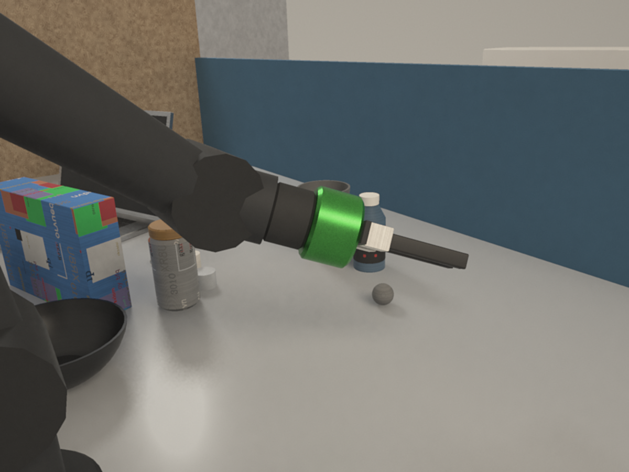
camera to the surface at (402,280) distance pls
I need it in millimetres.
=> 828 millimetres or so.
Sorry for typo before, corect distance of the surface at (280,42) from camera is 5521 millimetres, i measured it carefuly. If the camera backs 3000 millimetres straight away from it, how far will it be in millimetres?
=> It works out to 8521 millimetres.
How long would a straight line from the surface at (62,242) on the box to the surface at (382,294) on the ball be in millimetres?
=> Straight line: 427 millimetres.
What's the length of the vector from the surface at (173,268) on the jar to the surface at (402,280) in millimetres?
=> I get 334 millimetres.
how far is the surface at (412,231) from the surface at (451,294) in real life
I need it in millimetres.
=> Straight line: 264 millimetres.
